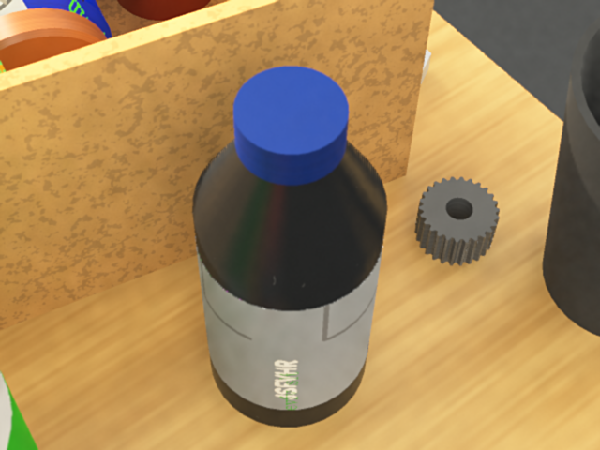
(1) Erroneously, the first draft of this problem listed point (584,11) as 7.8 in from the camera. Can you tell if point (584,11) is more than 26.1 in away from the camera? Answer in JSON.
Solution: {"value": true}
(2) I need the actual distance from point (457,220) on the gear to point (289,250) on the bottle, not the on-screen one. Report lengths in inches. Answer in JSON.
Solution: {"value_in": 5.1}
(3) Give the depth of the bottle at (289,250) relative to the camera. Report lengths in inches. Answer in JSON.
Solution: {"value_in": 11.4}
